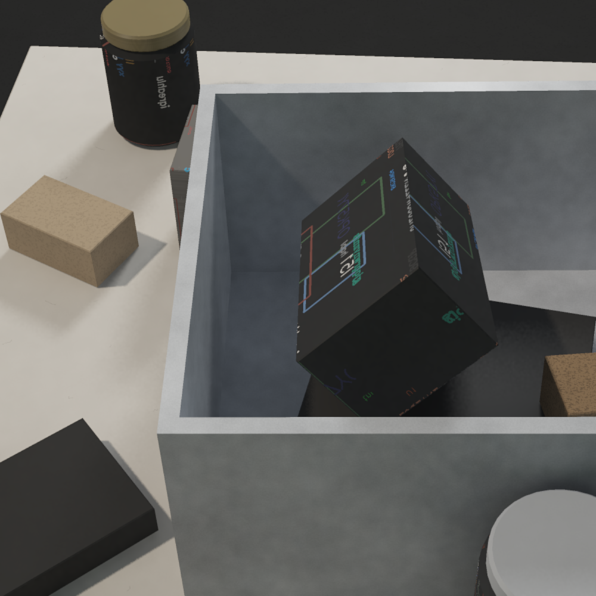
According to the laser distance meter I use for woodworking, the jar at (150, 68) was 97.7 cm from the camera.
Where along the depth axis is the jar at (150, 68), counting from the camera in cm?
97.7
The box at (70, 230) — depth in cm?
91.4
